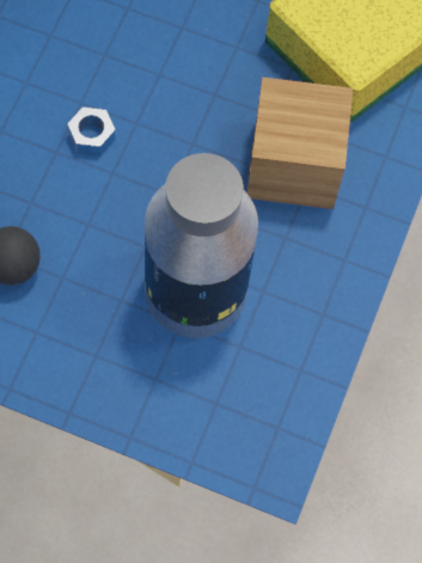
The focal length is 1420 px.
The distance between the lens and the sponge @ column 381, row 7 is 67cm.
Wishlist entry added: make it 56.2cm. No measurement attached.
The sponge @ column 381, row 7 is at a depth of 67cm.
